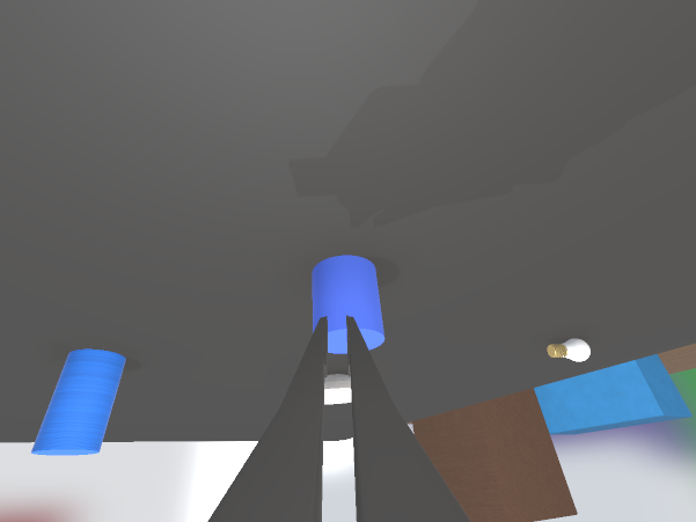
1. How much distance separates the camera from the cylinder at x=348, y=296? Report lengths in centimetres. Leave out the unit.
20.5
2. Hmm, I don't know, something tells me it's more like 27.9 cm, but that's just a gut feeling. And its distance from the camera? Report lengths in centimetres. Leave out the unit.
20.5
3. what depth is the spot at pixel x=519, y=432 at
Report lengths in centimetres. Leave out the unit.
186.8
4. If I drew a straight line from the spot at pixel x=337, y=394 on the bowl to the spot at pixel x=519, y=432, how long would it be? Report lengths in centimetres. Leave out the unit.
180.2
